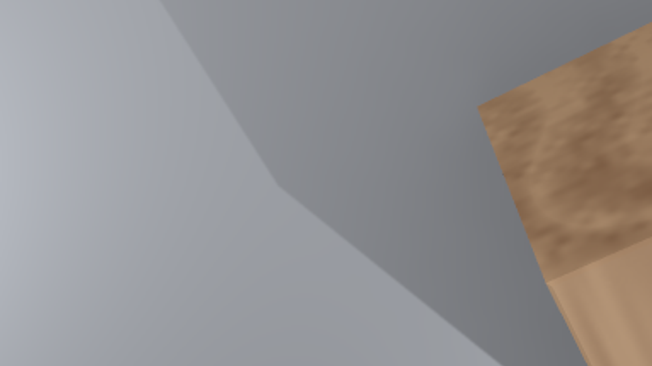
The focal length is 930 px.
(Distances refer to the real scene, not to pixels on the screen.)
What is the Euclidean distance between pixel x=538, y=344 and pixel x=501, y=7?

Approximately 7.1 centimeters.

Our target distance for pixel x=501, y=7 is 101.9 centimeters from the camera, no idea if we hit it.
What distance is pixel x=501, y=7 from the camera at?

Approximately 15.5 centimeters.

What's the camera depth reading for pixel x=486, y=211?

Approximately 17.3 centimeters.

